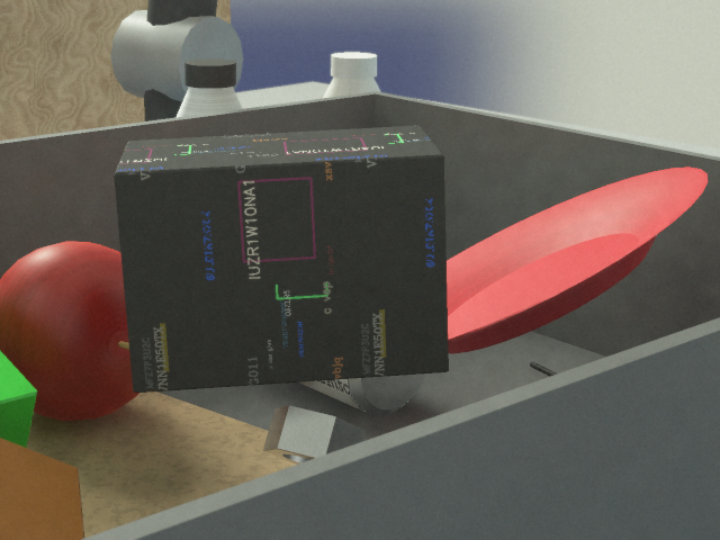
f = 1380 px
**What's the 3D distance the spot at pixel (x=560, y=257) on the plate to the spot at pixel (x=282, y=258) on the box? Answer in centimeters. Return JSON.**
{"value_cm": 17.9}

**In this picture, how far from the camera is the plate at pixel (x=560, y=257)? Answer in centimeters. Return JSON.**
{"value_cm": 62.1}

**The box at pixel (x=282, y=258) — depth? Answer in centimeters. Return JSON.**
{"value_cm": 48.6}

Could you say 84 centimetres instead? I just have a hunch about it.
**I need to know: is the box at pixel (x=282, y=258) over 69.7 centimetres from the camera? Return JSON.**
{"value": false}

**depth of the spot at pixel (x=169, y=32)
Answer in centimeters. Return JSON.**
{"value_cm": 100}

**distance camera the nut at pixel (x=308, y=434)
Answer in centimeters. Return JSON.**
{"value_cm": 51.4}

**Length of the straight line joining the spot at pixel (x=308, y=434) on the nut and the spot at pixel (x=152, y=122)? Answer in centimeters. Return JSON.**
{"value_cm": 28.2}

